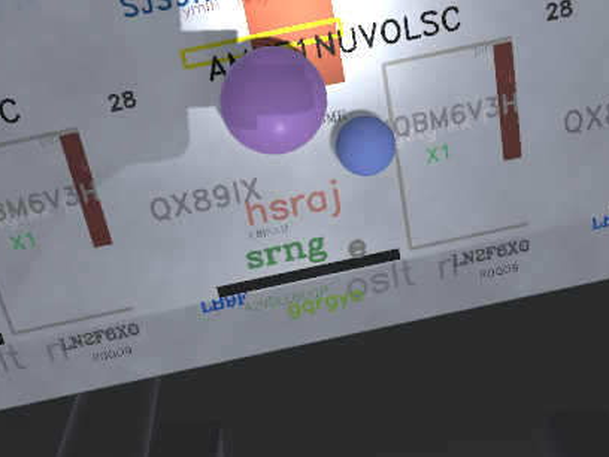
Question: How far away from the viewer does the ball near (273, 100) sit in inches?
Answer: 15.8 in

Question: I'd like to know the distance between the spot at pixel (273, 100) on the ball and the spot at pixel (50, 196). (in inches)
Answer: 7.1 in

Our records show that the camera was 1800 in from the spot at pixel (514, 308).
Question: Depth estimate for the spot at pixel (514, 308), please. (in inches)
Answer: Roughly 43.6 in. The 1800 in figure must have the wrong number or unit.

